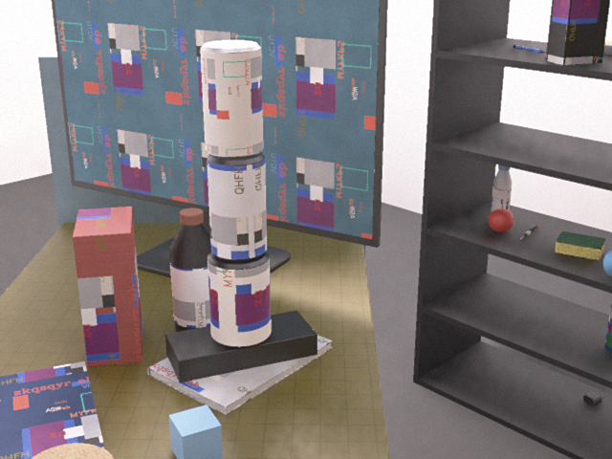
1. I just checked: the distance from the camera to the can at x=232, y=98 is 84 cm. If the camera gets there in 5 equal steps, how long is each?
16.8 cm
